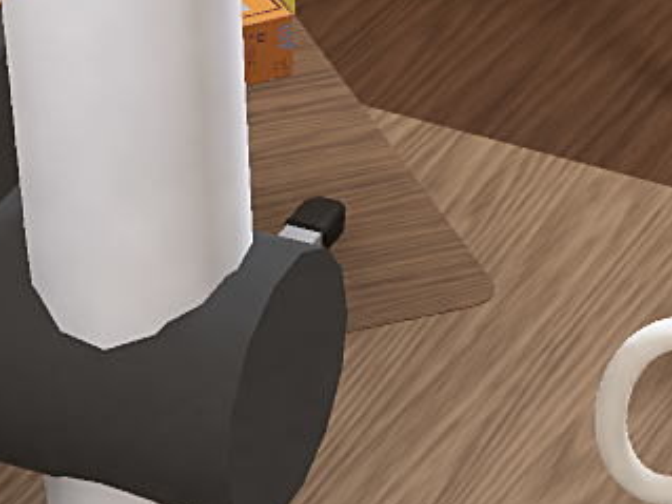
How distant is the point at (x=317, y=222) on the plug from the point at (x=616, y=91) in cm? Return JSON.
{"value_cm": 164.7}
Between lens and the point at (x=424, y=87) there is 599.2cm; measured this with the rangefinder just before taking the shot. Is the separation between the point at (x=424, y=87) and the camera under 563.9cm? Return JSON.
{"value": false}
